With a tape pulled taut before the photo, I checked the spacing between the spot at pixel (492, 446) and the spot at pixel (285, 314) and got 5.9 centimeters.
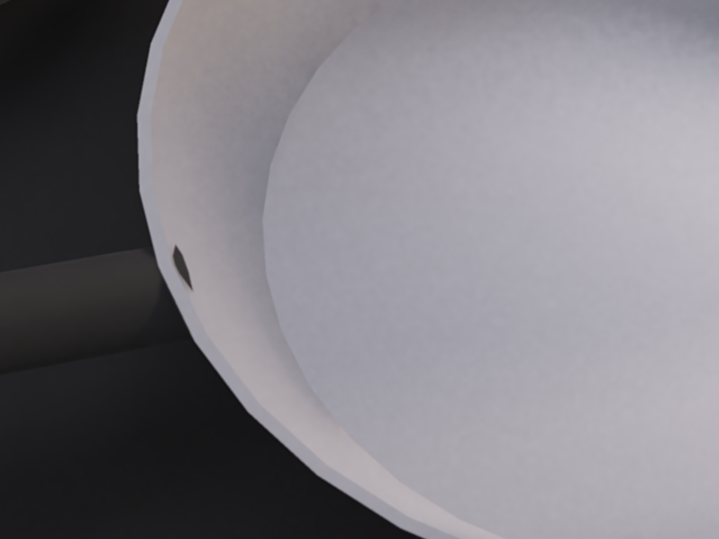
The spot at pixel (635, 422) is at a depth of 53.7 centimeters.
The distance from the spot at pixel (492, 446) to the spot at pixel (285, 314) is 5.9 centimeters.
